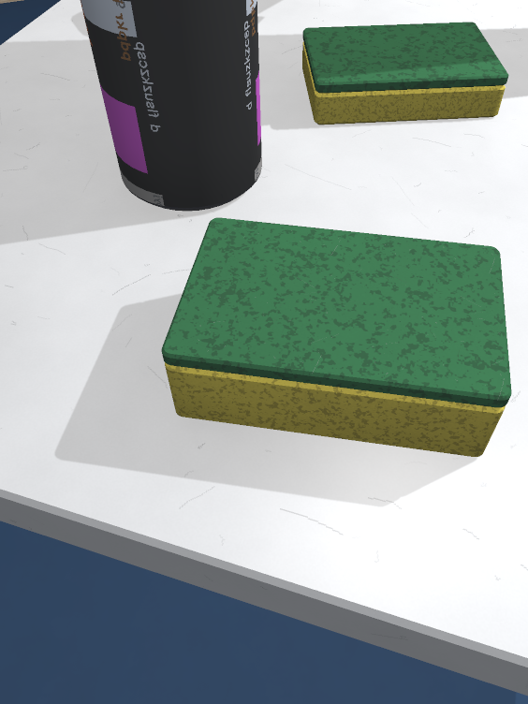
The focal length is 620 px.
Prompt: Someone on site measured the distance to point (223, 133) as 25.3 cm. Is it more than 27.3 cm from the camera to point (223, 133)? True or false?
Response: False.

